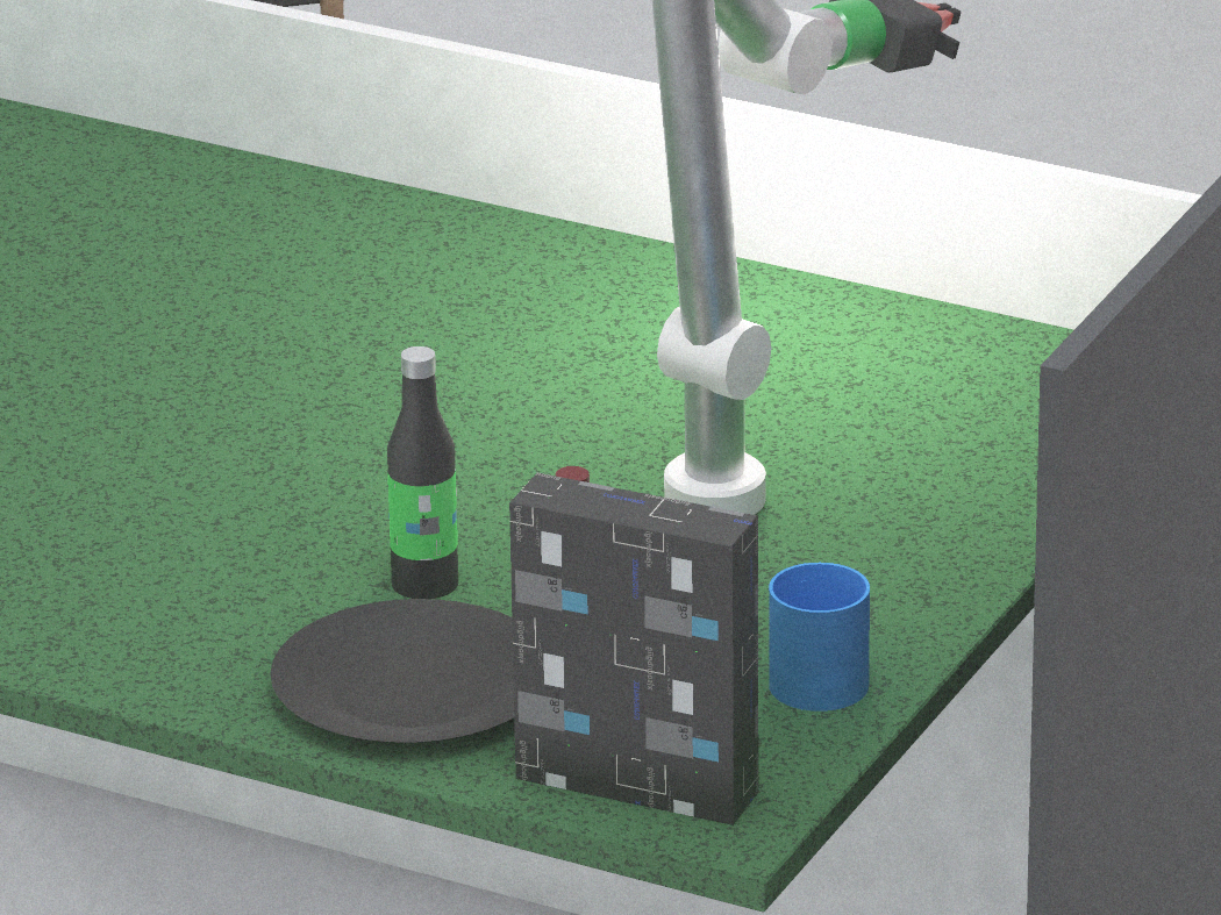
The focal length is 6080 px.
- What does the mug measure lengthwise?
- about 0.13 m
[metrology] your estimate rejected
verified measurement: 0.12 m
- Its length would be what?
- 0.12 m
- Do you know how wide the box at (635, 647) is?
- about 0.19 m
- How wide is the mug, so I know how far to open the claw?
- about 0.08 m
